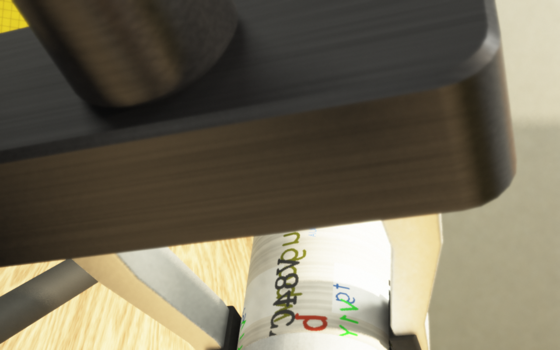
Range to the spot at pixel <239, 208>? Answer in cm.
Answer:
17.3 centimeters
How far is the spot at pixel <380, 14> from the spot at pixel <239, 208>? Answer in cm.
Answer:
5.5 centimeters
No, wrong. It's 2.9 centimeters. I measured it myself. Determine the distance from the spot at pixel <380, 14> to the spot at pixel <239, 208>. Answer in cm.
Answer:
2.9 centimeters
